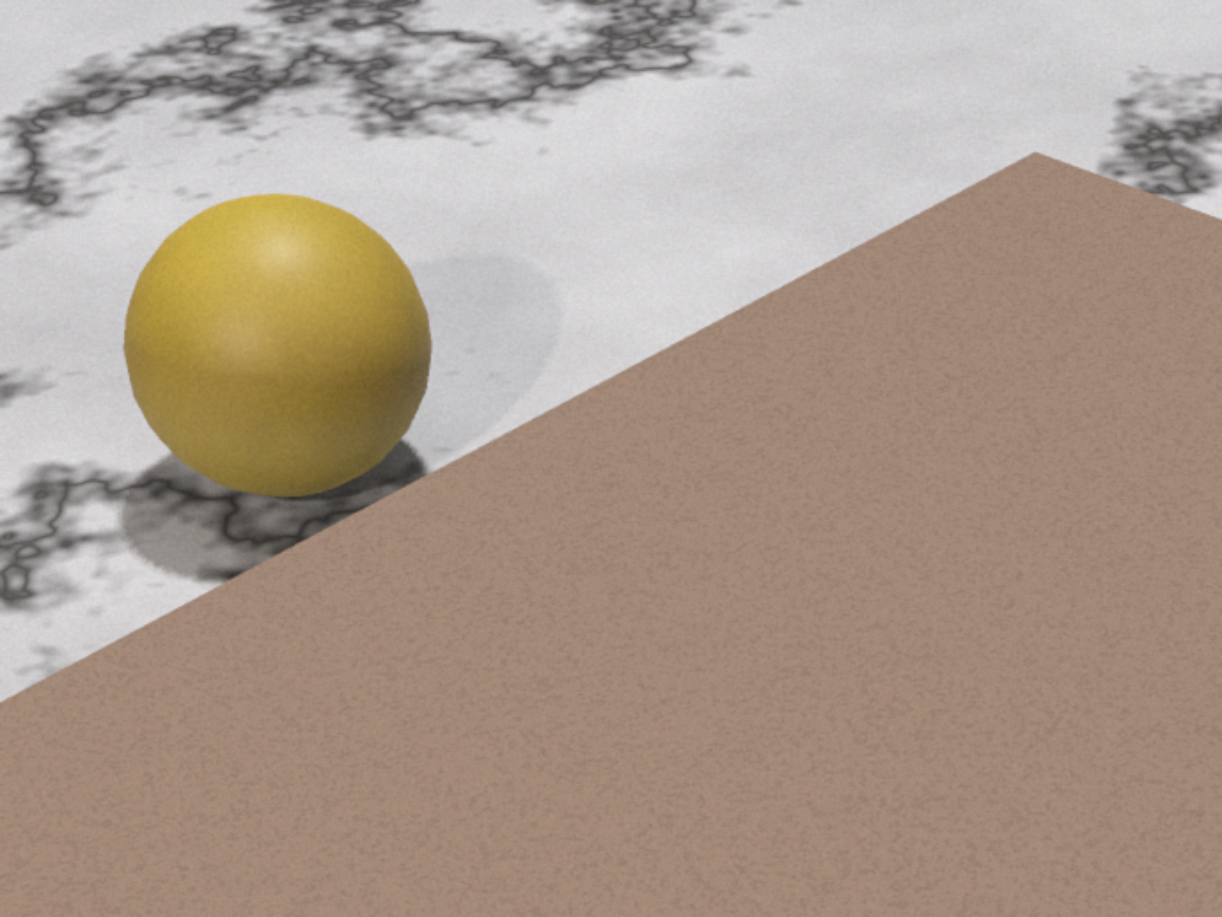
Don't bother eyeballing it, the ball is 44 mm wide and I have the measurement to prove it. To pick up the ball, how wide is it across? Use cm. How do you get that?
Physical size ≈ 4.4 cm, as given
Answer: 4.4 cm
